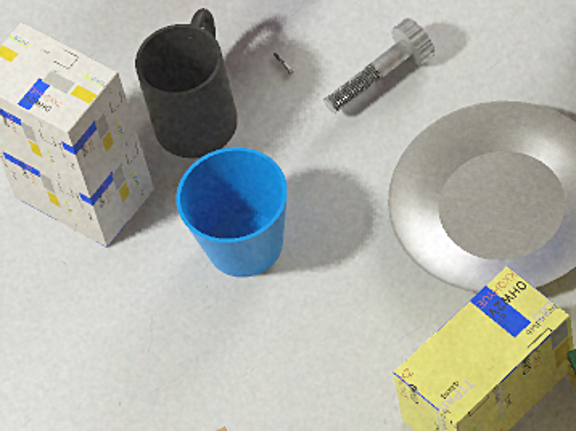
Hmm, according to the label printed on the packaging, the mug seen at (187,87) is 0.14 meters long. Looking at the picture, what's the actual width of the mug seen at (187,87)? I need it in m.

0.09 meters

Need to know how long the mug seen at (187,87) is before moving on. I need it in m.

0.14 meters end to end.

